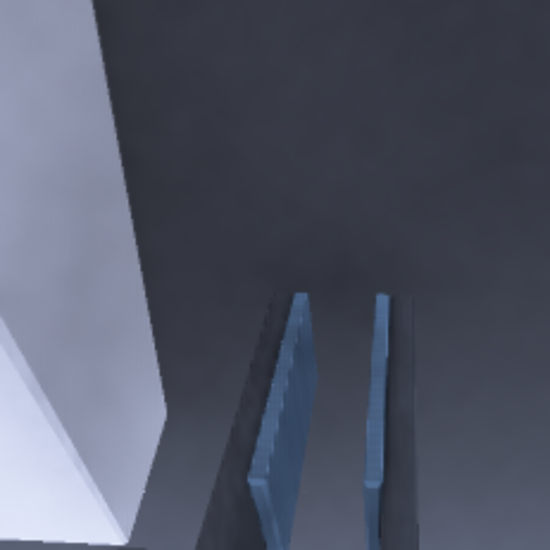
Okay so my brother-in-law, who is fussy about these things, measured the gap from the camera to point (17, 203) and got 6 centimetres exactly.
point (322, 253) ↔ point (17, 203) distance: 5.1 centimetres
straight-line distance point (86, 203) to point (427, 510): 20.9 centimetres
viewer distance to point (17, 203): 6 centimetres
